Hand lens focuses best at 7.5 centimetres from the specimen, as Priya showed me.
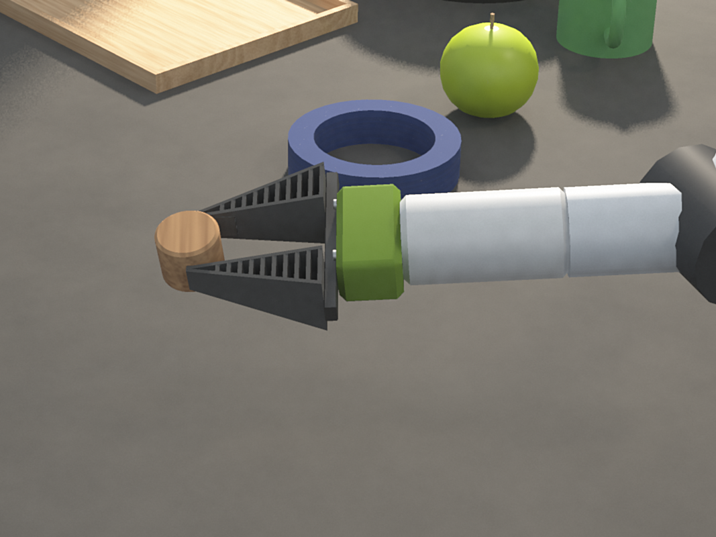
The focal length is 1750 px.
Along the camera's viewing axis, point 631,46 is 125.6 centimetres out.
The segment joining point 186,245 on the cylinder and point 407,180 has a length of 25 centimetres.
